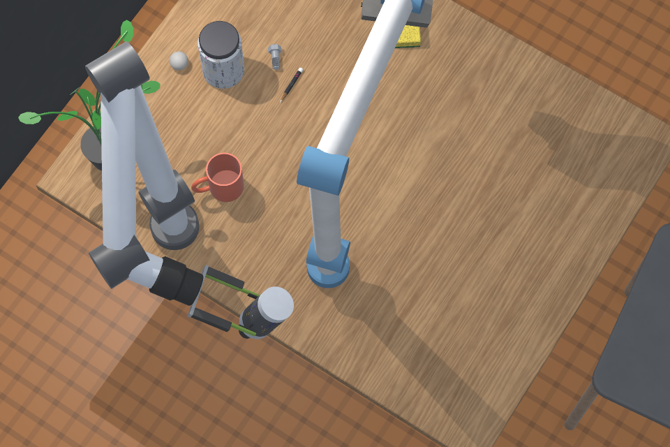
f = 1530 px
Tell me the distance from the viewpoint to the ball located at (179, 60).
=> 3.25 metres
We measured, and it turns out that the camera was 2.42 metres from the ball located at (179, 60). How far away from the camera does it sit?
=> 2.42 metres
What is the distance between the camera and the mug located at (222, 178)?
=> 2.38 metres
